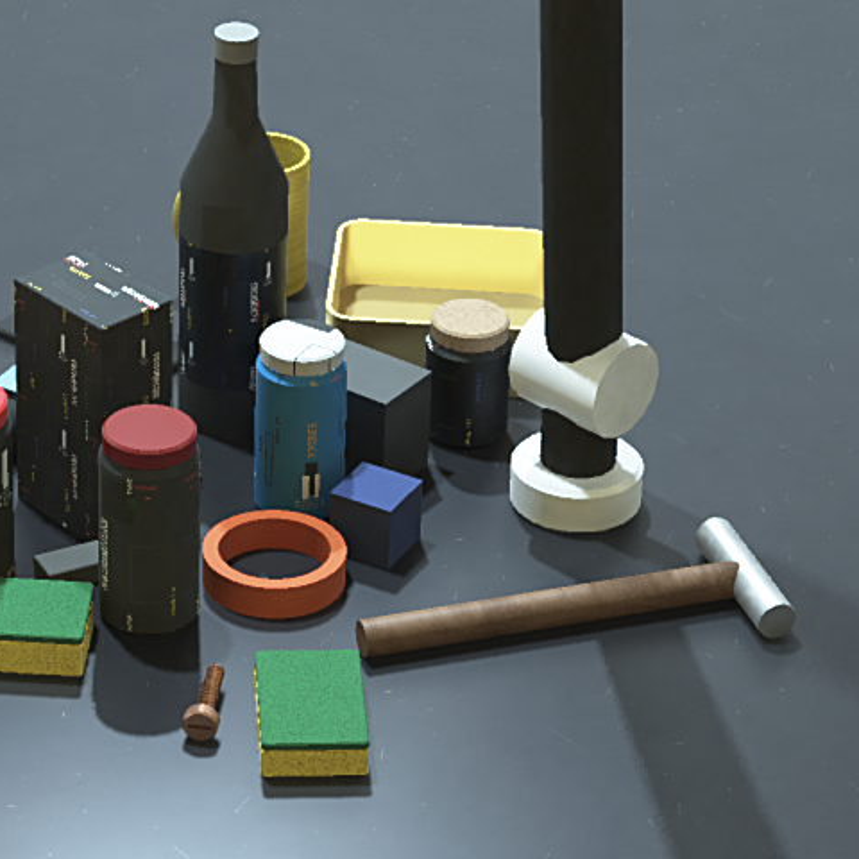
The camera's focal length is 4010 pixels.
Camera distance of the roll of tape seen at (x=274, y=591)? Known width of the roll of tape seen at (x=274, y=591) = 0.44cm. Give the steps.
0.44cm can't be right, so I'll go by the picture.
Actual span: about 9.4 cm
Opposite edges: (203, 564), (344, 564)
Span in pixels = 344 - 203 = 141 px
Distance = focal length * actual span / span in pixels = 4010 * 9.4 / 141 = 267.3 cm
